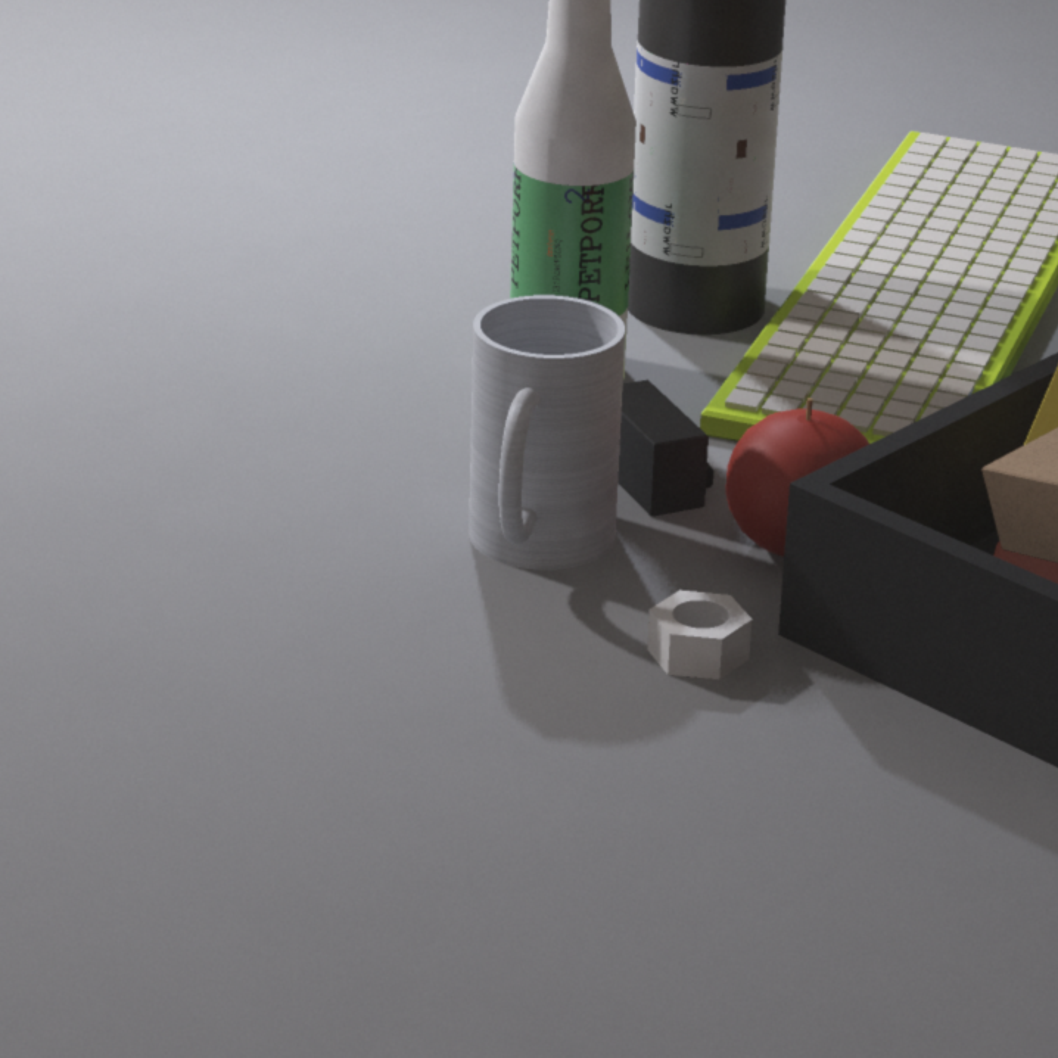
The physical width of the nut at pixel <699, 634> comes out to 0.04m.
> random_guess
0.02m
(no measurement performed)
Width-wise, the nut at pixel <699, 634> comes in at 0.04m.
